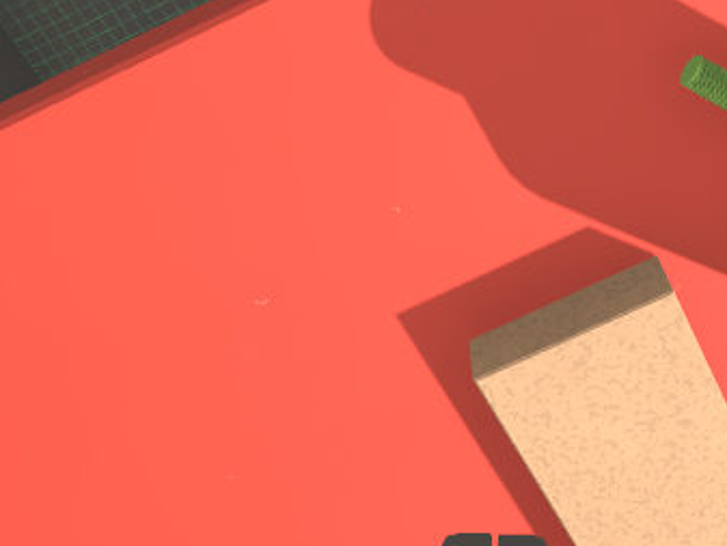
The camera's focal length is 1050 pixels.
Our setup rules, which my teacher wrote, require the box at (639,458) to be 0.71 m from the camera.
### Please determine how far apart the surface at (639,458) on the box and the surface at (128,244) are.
0.172 m

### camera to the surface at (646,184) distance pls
0.31 m

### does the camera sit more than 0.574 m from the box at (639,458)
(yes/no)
No

